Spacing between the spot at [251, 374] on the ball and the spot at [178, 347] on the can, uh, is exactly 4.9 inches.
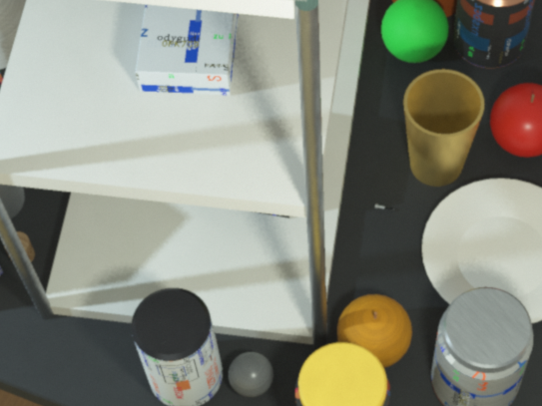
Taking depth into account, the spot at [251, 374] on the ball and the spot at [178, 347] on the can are 4.9 inches apart.
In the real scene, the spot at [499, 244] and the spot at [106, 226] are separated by 18.2 inches, point to point.
